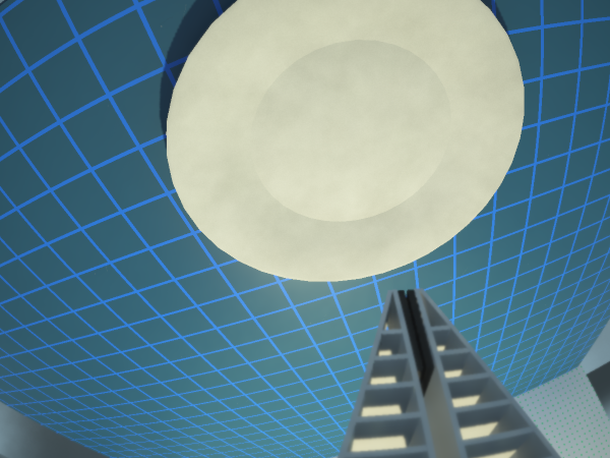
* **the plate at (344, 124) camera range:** 26.9 cm.
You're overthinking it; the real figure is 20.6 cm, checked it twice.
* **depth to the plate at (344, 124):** 20.6 cm.
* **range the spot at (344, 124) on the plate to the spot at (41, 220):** 20.4 cm.
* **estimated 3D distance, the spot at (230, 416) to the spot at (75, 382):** 20.1 cm.
